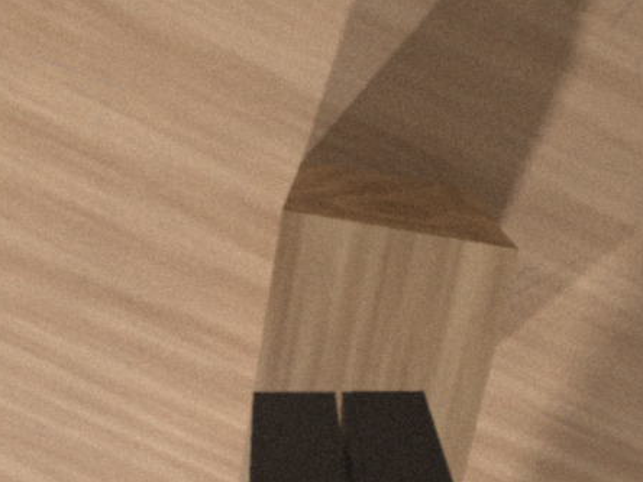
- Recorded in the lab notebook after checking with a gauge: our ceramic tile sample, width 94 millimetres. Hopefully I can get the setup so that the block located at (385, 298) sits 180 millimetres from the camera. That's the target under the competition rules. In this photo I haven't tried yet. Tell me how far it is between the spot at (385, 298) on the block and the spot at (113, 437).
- 135 millimetres
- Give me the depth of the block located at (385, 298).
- 162 millimetres
